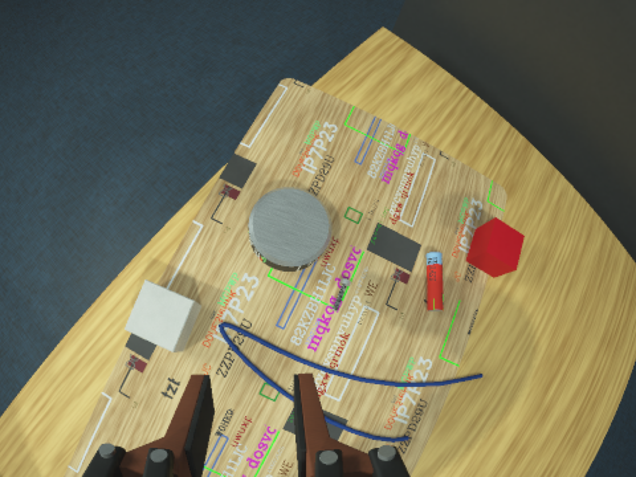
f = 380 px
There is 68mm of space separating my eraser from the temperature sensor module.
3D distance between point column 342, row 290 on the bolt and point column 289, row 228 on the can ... 87mm
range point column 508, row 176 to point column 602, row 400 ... 371mm
